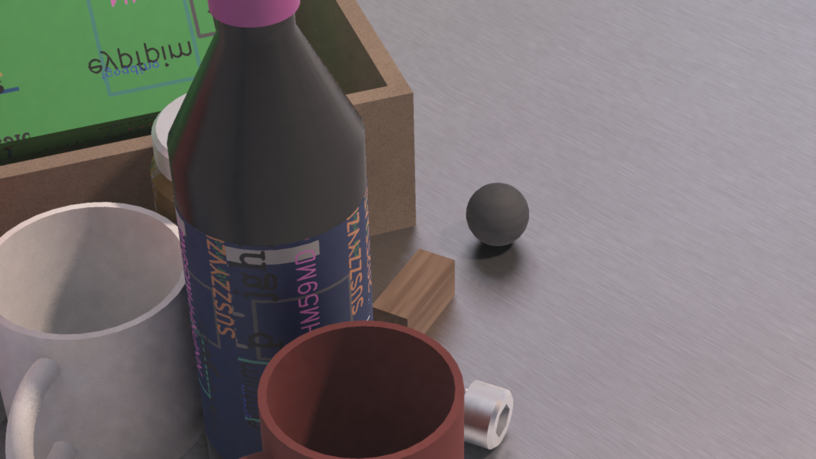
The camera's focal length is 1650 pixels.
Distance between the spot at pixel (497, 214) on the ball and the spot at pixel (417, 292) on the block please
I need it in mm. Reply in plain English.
From the spot at pixel (497, 214) on the ball to the spot at pixel (417, 292) on the block it is 61 millimeters.
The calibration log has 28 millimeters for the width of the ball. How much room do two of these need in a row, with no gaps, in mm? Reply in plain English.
That would be 56 millimeters.
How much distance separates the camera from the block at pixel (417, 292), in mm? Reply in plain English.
The block at pixel (417, 292) has a depth from the camera of 699 millimeters.
